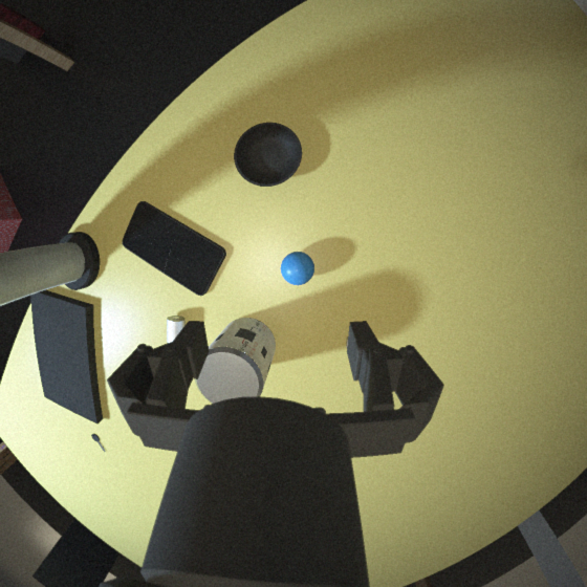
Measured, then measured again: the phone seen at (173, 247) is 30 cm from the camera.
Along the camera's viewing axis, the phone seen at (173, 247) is 30 cm out.
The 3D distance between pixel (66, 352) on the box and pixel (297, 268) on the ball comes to 34.3 cm.
